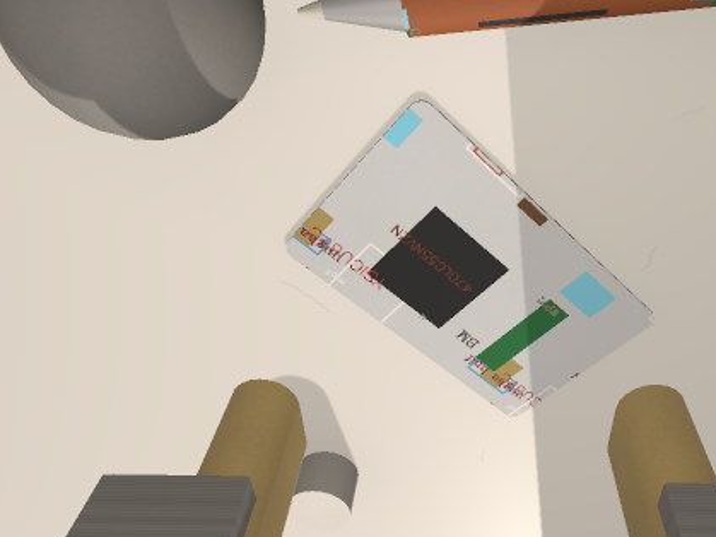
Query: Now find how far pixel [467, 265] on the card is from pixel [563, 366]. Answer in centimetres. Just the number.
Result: 4
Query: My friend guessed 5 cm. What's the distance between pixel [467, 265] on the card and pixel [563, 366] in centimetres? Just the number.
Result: 4
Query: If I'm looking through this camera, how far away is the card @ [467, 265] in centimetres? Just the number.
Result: 15
